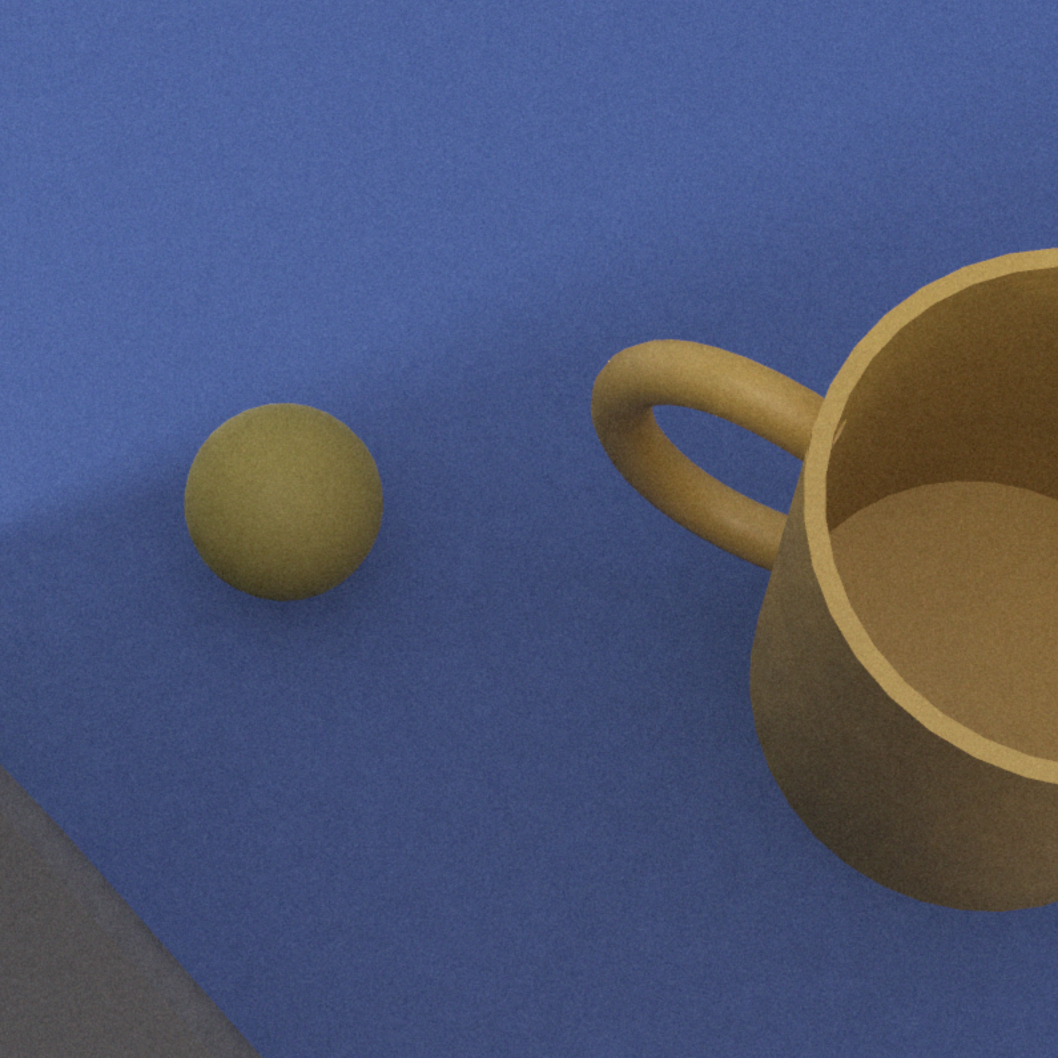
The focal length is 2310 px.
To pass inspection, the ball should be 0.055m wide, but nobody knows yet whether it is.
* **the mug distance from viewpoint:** 0.41m
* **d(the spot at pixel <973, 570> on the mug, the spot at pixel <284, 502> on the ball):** 0.123m
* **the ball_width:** 0.034m
